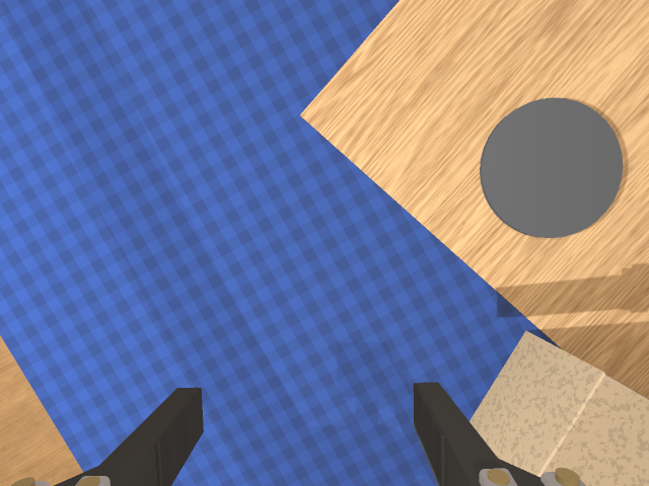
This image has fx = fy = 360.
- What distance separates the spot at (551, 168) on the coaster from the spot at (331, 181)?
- About 5.6 in, straight-line.
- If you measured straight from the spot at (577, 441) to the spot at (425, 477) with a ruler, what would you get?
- Close to 4.4 in.
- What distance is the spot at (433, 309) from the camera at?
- I'd estimate 9.5 in.
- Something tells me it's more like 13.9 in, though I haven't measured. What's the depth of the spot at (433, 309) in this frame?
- 9.5 in or so.
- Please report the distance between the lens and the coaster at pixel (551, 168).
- Its depth is about 9 in.
